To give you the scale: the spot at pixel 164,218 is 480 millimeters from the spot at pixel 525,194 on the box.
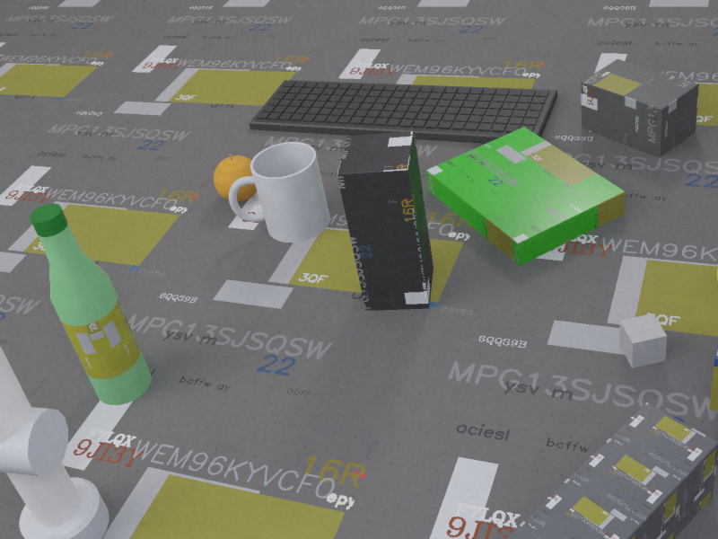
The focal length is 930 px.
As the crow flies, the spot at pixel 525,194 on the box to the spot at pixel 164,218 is 480 millimeters.
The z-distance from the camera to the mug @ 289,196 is 1115 millimeters.
